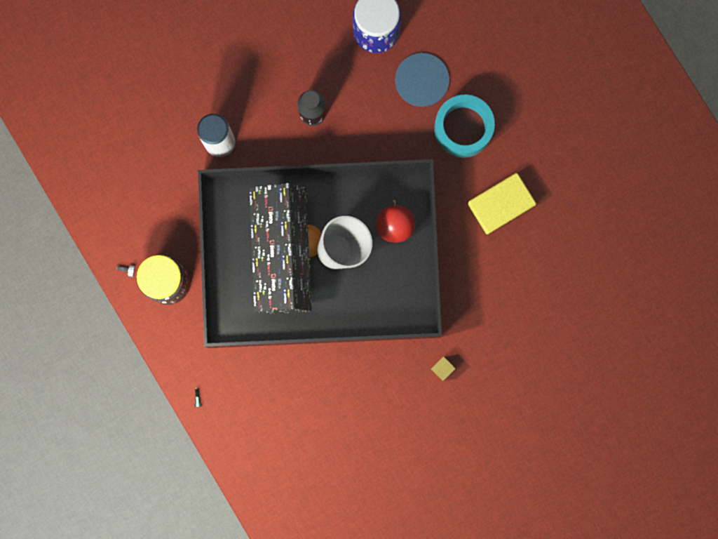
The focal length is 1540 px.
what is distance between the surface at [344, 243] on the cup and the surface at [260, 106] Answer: My estimate is 0.29 m.
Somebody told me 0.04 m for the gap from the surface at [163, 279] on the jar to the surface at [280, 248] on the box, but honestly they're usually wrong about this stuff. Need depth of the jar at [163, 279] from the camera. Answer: About 2.55 m from the camera.
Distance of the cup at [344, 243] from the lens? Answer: 2.64 m, roughly.
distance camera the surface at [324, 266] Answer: Maybe 2.68 m.
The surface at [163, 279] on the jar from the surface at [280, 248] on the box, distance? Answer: Straight line: 0.2 m.
